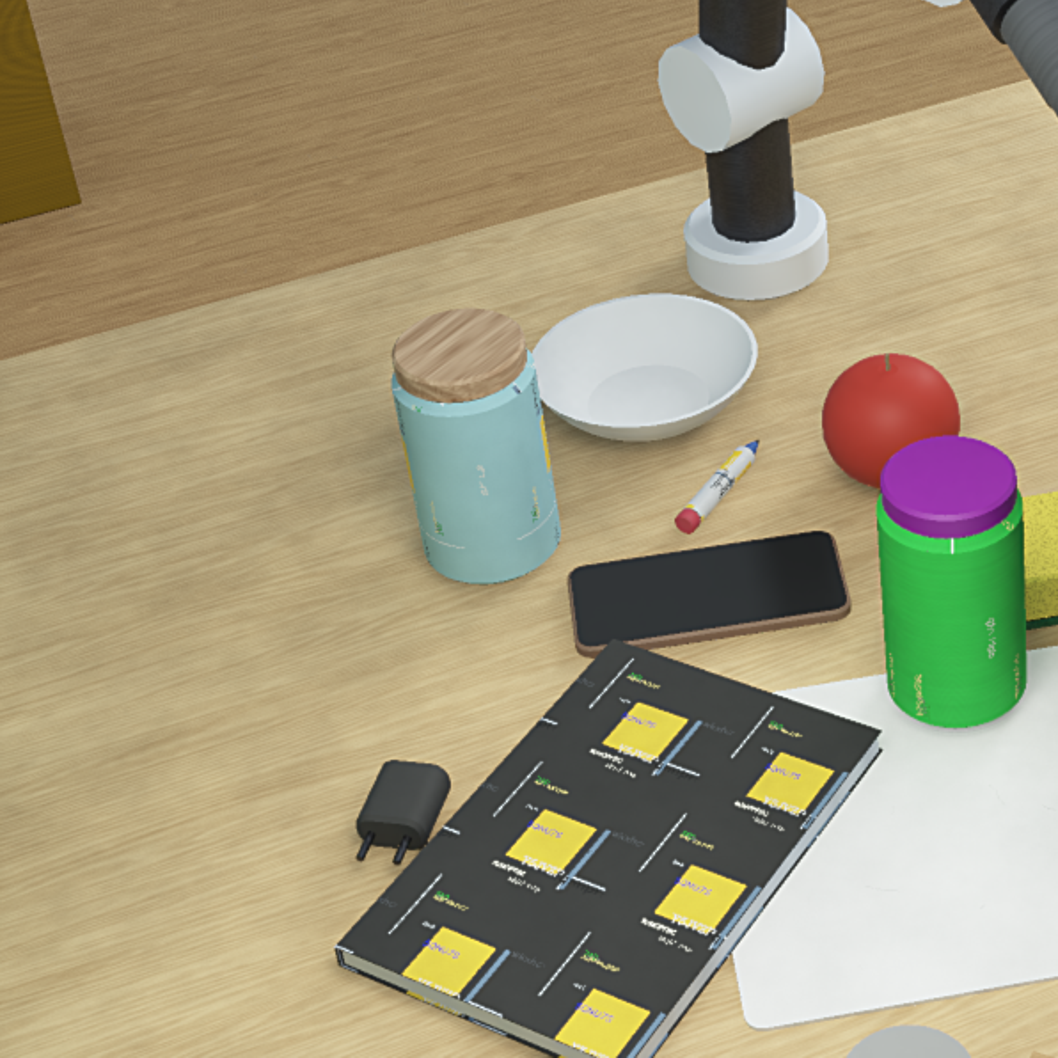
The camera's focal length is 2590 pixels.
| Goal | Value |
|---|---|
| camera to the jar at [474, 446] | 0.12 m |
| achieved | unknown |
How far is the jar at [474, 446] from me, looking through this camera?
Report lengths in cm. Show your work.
True size ≈ 15.4 cm
Opposite edges: (452, 311), (497, 583)
Size in the image = √((497 − 452)² + (583 − 311)²) = 276 px
Depth = focal length × true size / size in the image = 2590 × 15.4 / 276 = 144.5 cm
